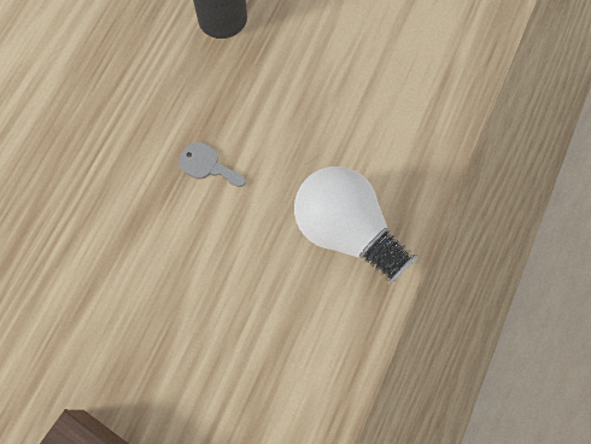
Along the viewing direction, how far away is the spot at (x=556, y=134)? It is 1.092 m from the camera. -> 1.092 m
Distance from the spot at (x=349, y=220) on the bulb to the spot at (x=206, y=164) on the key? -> 0.085 m
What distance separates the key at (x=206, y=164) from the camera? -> 0.308 m
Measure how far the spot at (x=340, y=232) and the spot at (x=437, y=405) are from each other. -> 0.764 m
